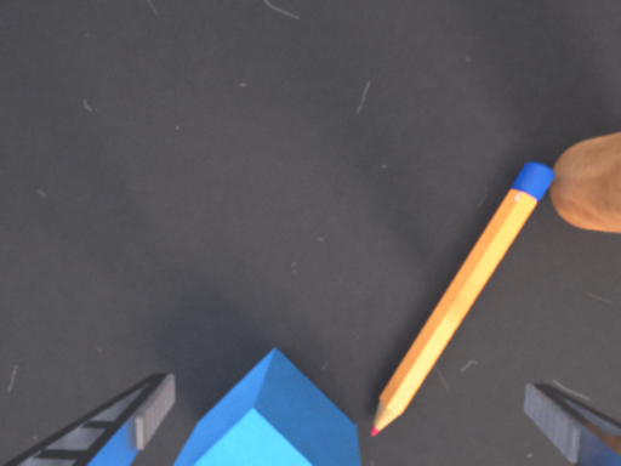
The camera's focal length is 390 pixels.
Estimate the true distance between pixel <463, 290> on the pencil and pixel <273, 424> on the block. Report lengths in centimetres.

7.5 cm

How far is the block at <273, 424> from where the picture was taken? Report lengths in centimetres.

10.6 cm

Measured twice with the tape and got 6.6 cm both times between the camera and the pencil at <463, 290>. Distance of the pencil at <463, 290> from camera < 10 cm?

Yes

